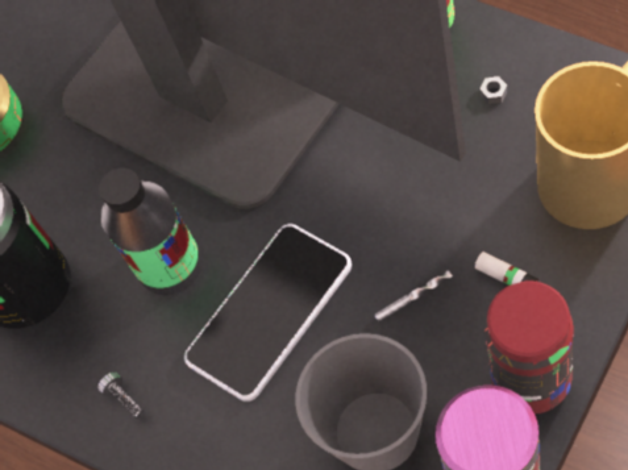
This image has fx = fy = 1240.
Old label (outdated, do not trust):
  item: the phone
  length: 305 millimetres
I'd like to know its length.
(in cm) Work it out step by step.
Distance from the camera ≈ 97.6 cm
Edges: (215, 382), (320, 240)
Size in pixels = √((320 − 215)² + (382 − 240)²) = 177 px
True size = distance from the camera × size in pixels / focal length = 97.6 × 177 / 1240 = 13.9 cm
